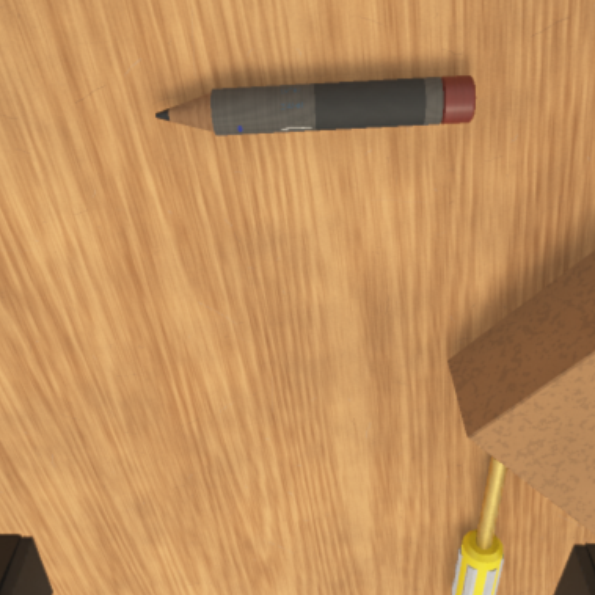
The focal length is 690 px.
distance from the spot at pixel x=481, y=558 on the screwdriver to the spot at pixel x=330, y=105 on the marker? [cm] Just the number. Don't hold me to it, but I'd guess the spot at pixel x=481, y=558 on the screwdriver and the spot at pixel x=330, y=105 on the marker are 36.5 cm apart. 27.4
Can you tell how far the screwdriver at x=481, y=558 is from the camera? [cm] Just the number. 39.2
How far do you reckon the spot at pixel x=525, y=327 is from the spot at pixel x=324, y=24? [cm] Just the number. 15.7
